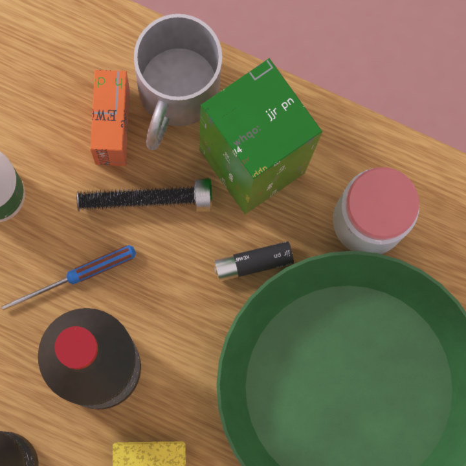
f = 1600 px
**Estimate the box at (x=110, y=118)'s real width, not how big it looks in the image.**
around 0.03 m

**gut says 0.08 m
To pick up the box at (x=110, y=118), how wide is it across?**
around 0.03 m

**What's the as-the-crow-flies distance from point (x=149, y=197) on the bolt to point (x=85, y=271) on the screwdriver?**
around 0.09 m

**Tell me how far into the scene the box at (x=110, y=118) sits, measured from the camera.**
around 1.39 m

